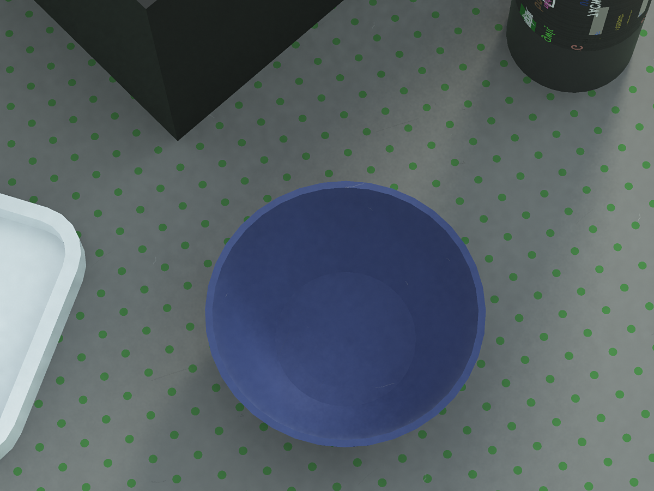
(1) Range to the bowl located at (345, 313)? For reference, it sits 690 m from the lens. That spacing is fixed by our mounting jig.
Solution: Roughly 687 mm. The 690 m figure must have the wrong number or unit.
